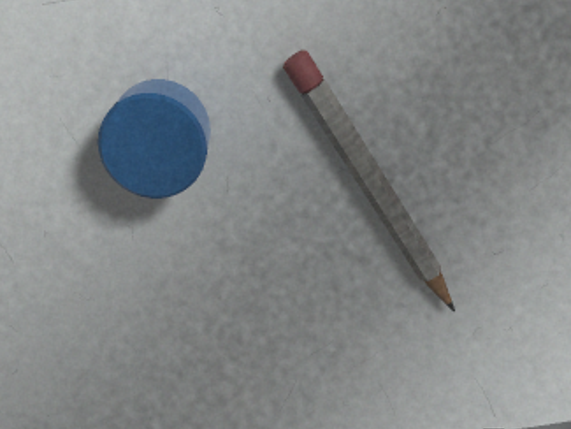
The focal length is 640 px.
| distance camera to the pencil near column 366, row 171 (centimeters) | 21.8 |
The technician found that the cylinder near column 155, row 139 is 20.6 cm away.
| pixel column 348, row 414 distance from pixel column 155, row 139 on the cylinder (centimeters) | 15.6 |
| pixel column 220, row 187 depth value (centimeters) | 24.1 |
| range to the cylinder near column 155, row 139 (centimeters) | 20.6 |
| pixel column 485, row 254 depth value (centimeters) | 25.8 |
